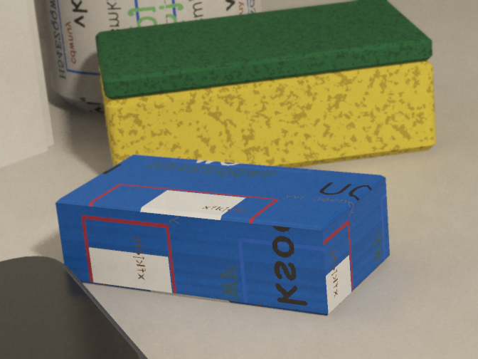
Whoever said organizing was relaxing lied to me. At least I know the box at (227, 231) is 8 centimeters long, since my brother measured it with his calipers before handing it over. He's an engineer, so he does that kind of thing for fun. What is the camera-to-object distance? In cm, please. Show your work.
True span = 8.0 cm, as given
Endpoints: (57, 220), (389, 248)
Apparent span = √((389 − 57)² + (248 − 220)²) = 333 px
Focal length ≈ 1460 px
Distance from the camera = focal length × true span ÷ apparent span = 1460 × 8.0 ÷ 333 = 35.1 cm
